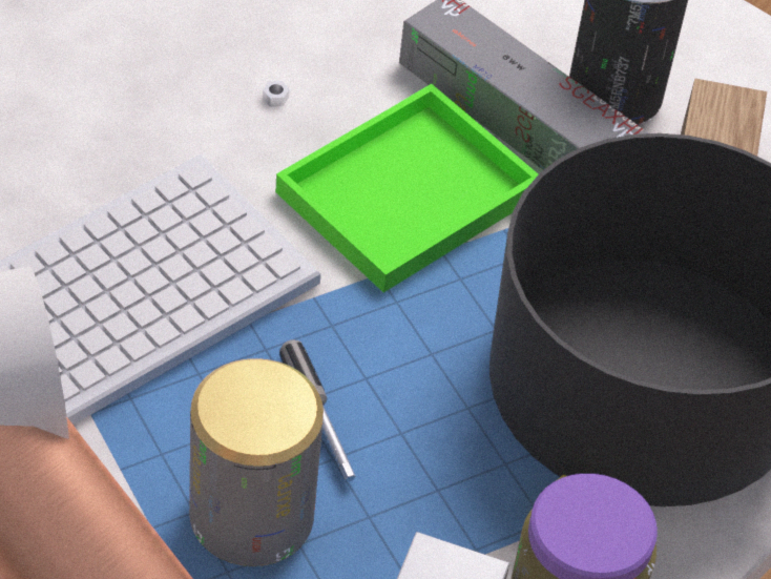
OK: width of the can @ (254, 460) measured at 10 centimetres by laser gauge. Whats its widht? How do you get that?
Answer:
Physical span ≈ 10.0 cm (as stated)
No estimate is needed, so the answer is 10.0 cm.
